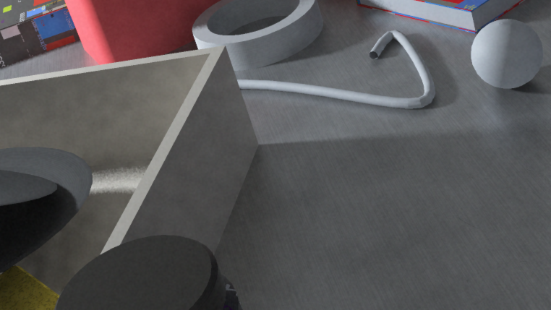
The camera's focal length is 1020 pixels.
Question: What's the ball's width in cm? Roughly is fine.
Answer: 4 centimeters

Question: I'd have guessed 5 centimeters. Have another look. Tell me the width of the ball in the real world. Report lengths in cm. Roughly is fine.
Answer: 4 centimeters

